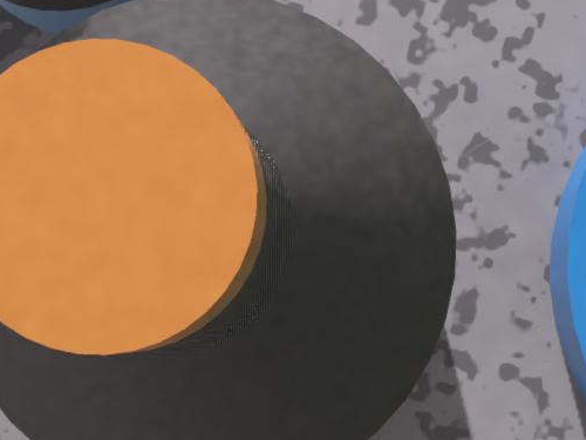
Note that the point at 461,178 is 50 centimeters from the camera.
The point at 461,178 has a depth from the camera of 50 centimeters.
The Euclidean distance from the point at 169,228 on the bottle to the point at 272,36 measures 10 centimeters.
